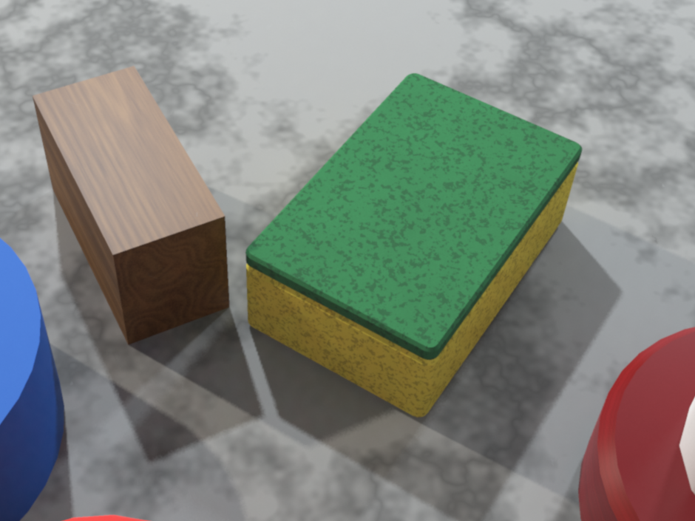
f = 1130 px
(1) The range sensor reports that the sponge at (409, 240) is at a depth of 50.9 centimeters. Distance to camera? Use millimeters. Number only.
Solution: 509
